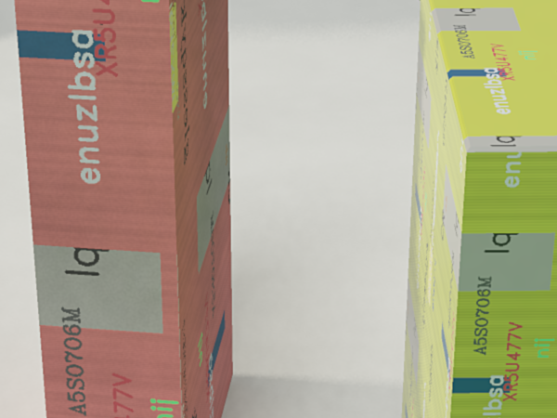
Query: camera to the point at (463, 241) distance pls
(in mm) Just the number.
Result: 341
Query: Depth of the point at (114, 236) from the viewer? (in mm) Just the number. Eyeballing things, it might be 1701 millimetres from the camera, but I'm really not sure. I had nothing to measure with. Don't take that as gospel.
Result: 446
